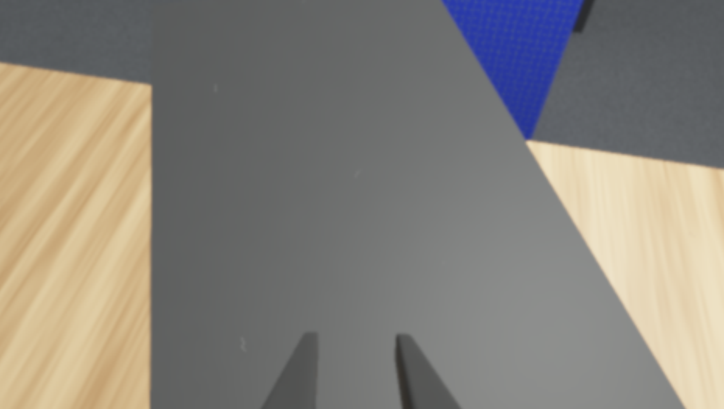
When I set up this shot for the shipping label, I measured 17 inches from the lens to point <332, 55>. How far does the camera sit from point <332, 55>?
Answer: 17 inches
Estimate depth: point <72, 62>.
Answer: 83.4 inches
